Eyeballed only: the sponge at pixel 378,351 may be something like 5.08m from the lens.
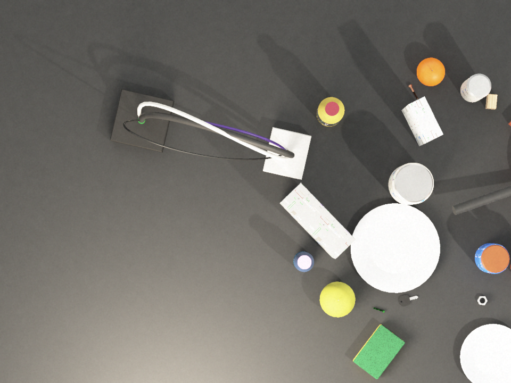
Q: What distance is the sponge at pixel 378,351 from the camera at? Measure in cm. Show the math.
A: Physical span ≈ 10.3 cm
Opposite edges: (364, 370), (392, 333)
Span in the image = √((392 - 364)² + (370 - 333)²) = 46 px
Focal length ≈ 1770 px
Depth = focal length × physical span / span in the image = 1770 × 10.3 / 46 = 396.3 cm
